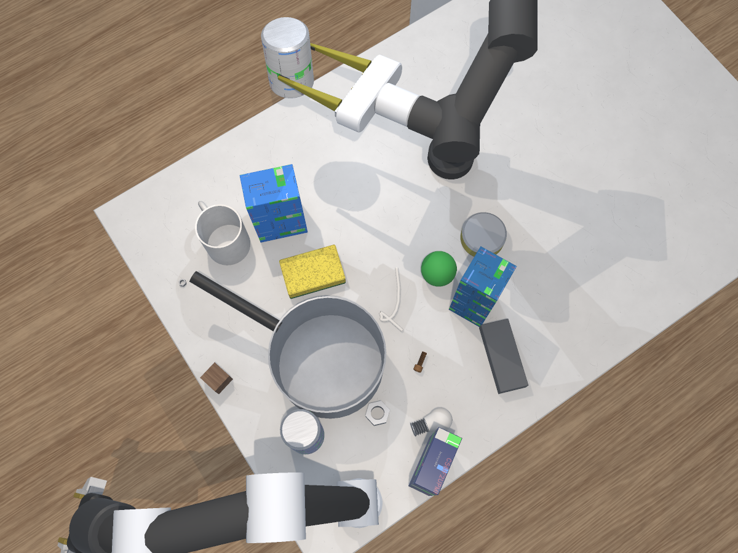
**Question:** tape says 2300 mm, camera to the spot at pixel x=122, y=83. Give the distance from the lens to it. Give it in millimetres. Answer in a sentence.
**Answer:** It's 2300 mm away.

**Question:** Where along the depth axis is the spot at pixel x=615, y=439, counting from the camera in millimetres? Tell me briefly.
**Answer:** Depth: 1977 mm.

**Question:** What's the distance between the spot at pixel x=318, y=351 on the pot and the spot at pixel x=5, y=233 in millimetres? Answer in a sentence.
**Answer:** I get 1307 mm.

